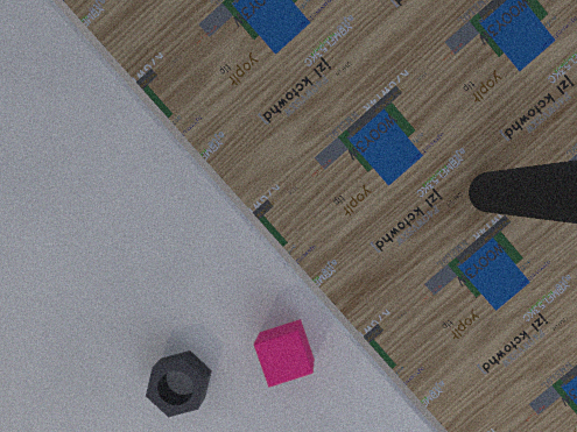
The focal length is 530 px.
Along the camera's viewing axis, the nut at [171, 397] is 25.8 centimeters out.
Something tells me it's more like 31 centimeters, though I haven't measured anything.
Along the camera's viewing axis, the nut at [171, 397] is 25.8 centimeters out.
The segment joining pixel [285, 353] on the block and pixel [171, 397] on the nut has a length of 6.4 centimeters.
